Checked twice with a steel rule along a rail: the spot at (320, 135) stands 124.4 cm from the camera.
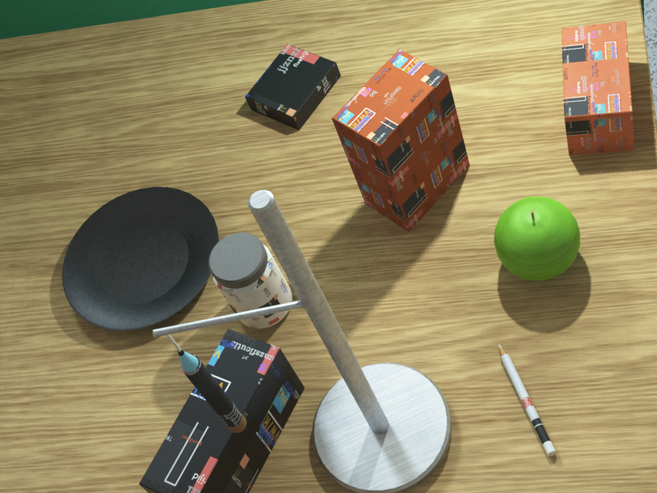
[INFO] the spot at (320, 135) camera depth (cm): 124.4
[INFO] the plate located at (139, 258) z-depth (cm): 121.2
